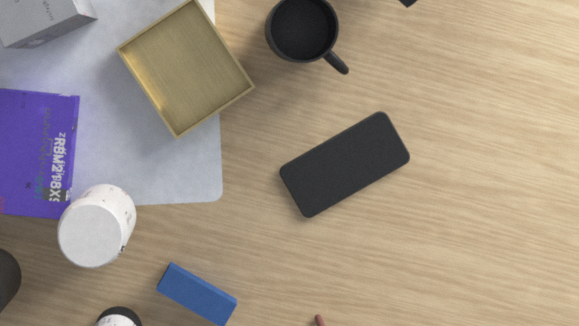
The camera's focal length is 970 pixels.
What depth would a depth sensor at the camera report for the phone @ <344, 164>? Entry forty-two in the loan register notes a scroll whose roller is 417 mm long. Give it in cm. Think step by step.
Real size ≈ 15.1 cm
Endpoints: (291, 194), (398, 133)
Size in the image = √((398 - 291)² + (194 - 133)²) = 123 px
Depth = focal length × real size / size in the image = 970 × 15.1 / 123 = 119.1 cm
